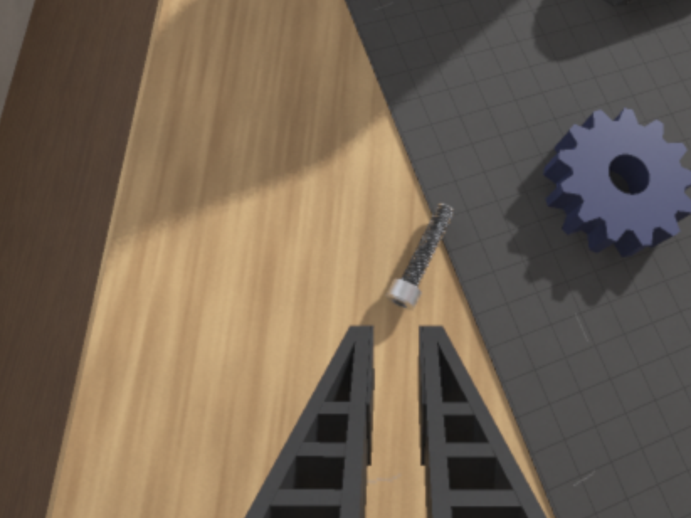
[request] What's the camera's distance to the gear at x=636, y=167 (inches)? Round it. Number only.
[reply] 9
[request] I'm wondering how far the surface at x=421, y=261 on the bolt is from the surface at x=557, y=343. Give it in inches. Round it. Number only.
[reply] 2
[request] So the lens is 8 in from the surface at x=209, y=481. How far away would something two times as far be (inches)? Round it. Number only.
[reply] 16
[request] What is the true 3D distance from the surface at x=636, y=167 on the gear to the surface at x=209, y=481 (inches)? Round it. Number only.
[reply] 7
